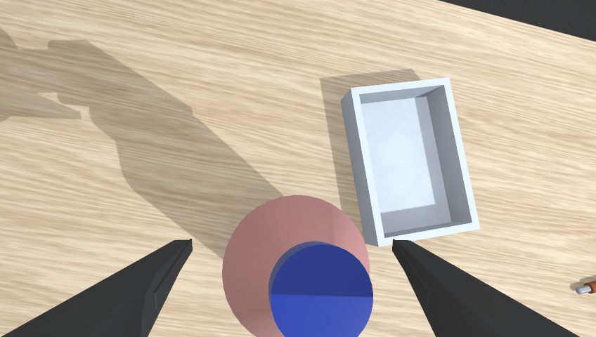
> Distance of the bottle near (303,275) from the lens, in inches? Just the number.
4.1
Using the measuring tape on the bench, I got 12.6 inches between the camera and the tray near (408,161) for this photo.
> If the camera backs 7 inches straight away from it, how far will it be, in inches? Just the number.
19.6
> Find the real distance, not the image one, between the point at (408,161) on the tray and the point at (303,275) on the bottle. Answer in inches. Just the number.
9.2
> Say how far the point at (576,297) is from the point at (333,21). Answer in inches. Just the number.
13.2
